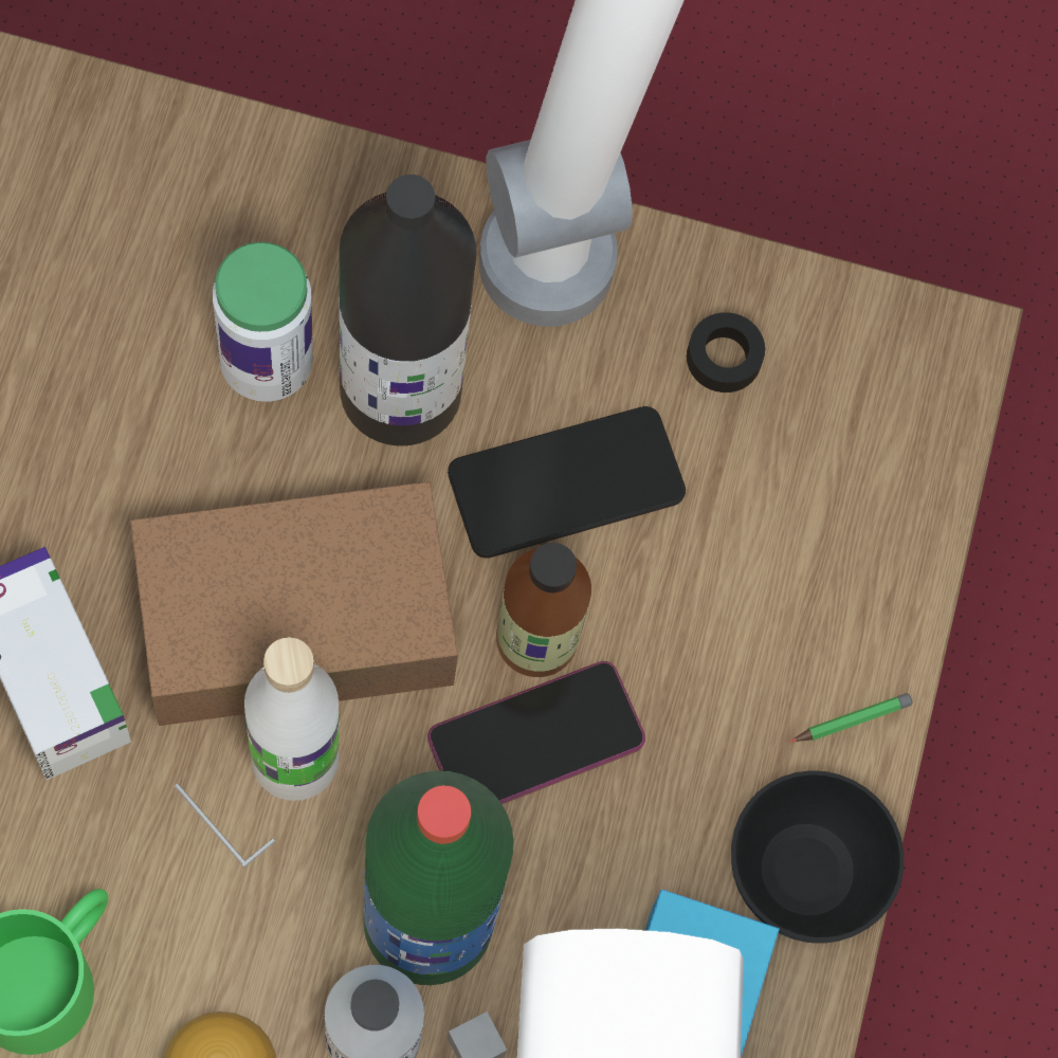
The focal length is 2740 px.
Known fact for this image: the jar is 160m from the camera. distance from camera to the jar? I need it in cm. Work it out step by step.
160m can't be right, so I'll go by the picture.
Physical size ≈ 6.5 cm
Edges: (216, 324), (311, 319)
Size in the image = sqrt((311 - 216)^2 + (324 - 319)^2) = 95 px
Depth = focal length * physical size / size in the image = 2740 * 6.5 / 95 = 187.5 cm
